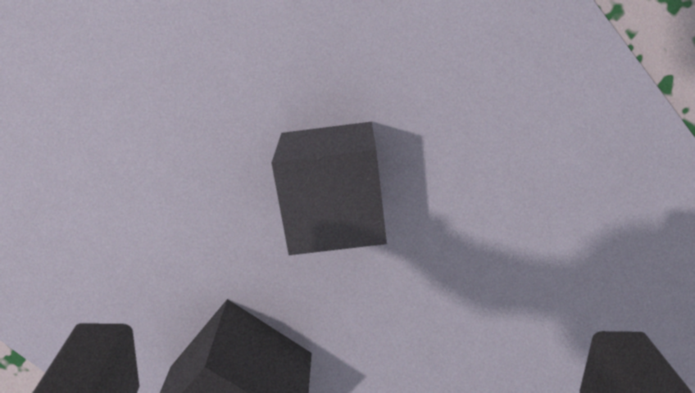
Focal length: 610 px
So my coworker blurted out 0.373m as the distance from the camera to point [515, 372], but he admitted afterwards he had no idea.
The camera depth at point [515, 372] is 0.219m.
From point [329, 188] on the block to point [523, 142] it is 0.065m.
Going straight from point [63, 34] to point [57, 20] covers 0.004m.
